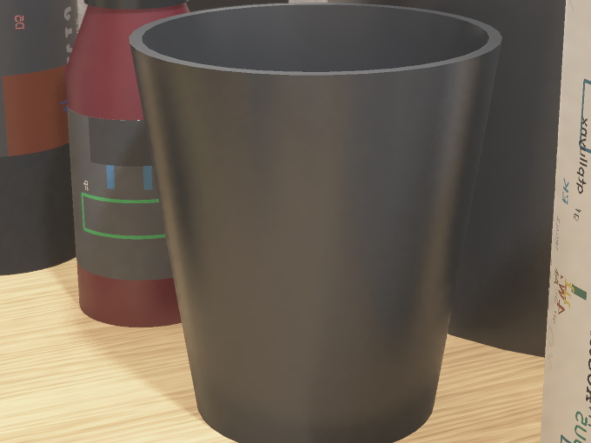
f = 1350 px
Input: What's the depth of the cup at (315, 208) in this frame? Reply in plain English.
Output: The camera is 11.6in from the cup at (315, 208).
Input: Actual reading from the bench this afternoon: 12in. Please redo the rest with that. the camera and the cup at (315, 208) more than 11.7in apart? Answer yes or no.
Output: Yes
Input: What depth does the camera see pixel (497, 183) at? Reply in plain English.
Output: 15in.
